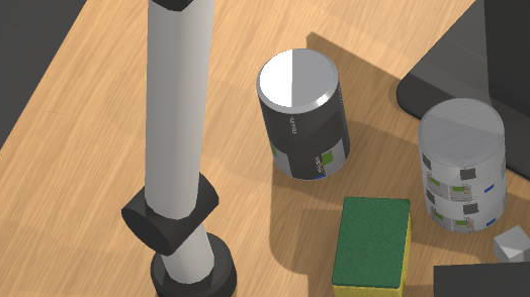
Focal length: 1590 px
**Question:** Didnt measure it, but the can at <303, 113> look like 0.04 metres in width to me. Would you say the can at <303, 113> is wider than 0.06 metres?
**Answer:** Yes.

